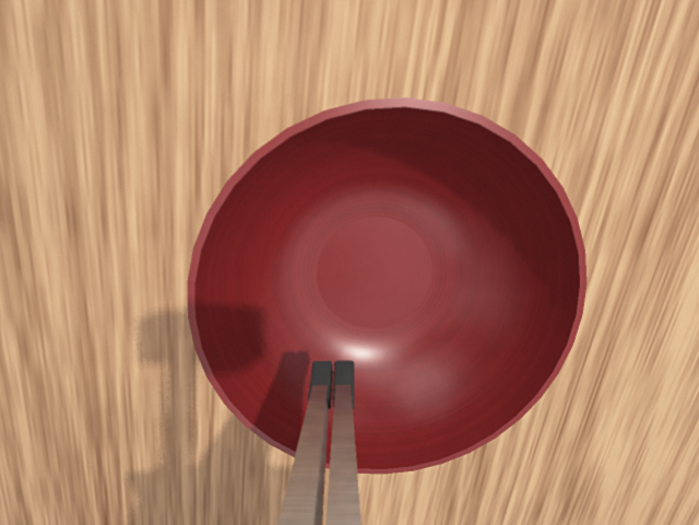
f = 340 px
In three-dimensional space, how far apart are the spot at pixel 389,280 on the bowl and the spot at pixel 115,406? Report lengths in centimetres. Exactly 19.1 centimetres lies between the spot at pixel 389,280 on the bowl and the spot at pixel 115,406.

19.1 centimetres

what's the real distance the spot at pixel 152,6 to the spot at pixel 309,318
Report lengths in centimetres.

17.3 centimetres

